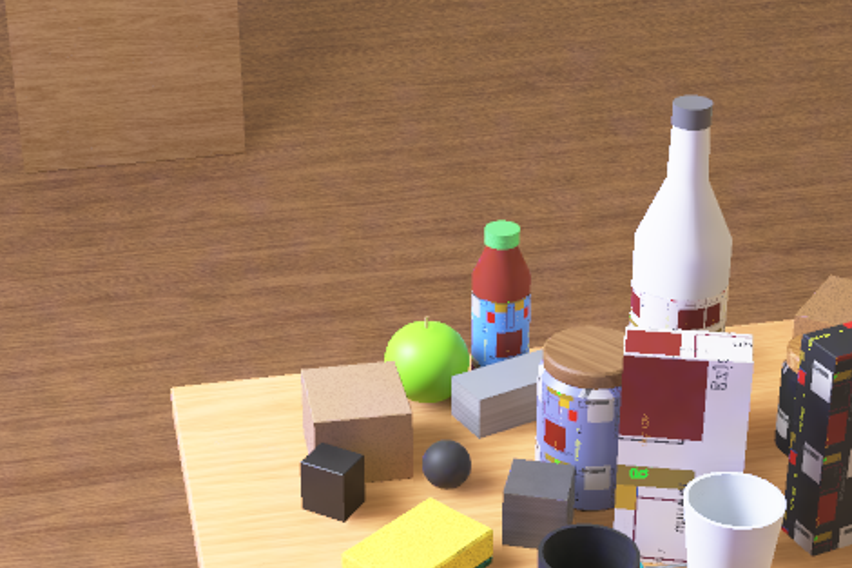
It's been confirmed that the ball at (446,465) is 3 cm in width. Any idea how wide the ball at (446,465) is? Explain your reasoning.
Actual size ≈ 3.0 cm (from the question)
So the width is 3.0 cm.
